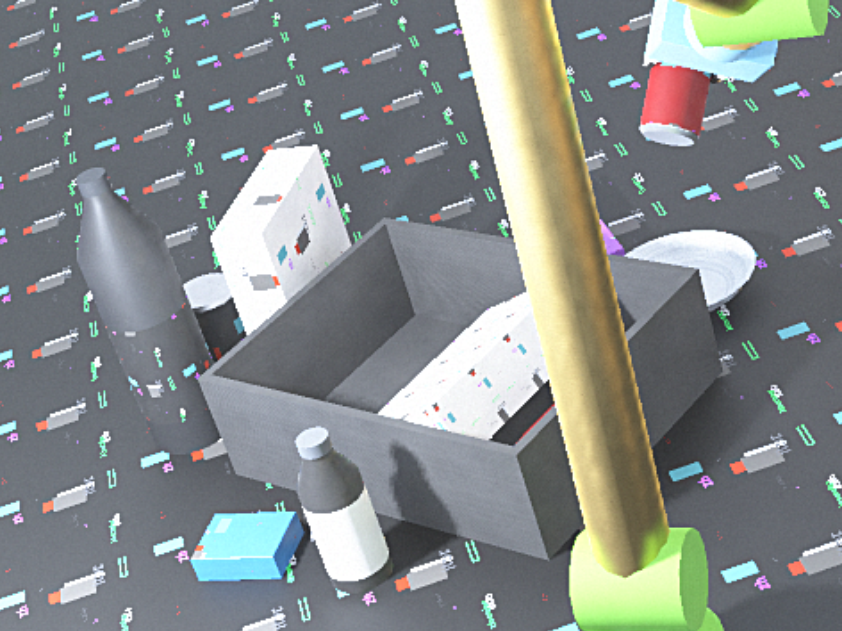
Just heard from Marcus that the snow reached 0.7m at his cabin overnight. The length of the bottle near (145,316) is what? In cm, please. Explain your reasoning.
Depth ≈ 215.9 cm
Endpoints: (88, 169), (200, 449)
Size in pixels = sqrt((200 - 88)^2 + (449 - 169)^2) = 302 px
Focal length ≈ 2160 px
Actual size = depth * size in pixels / focal length = 215.9 * 302 / 2160 = 30.2 cm
